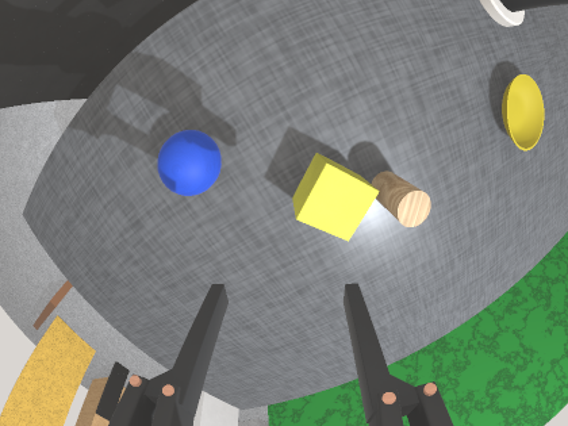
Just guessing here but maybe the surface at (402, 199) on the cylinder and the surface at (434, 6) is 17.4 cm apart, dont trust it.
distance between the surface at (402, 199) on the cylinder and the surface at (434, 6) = 22.6 cm
